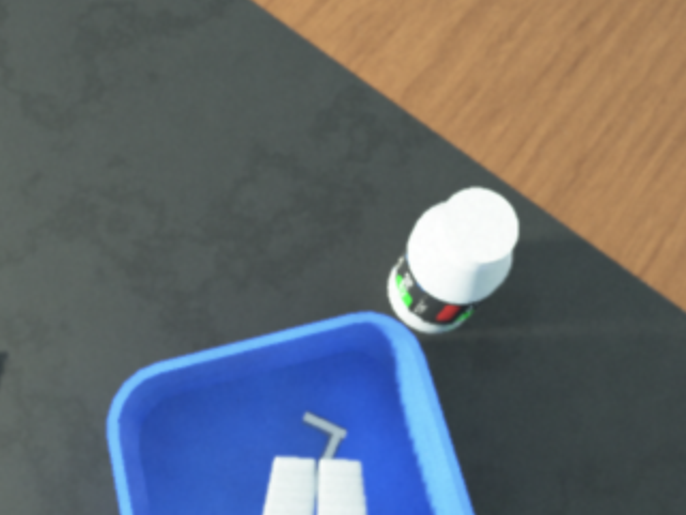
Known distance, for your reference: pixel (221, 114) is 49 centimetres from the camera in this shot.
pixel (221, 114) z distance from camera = 49 centimetres
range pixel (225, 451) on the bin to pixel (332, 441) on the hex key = 5 centimetres
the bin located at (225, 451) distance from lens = 43 centimetres
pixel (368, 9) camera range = 164 centimetres
